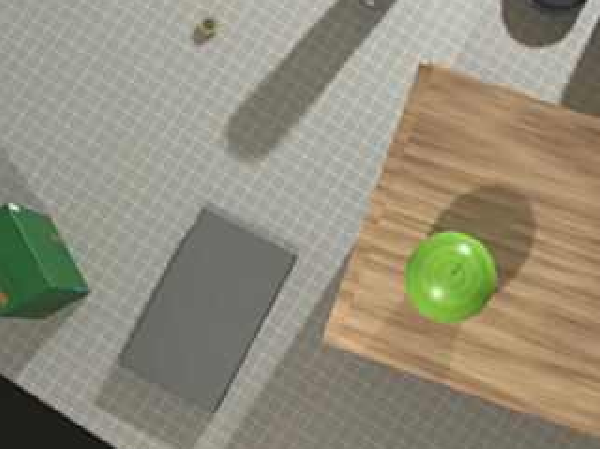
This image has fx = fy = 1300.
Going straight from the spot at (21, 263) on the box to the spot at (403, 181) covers 479 millimeters.
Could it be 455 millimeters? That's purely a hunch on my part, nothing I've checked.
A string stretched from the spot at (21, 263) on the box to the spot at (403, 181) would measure 479 millimeters.
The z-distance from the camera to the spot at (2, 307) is 1339 millimeters.
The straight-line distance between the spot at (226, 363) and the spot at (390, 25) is 427 millimeters.
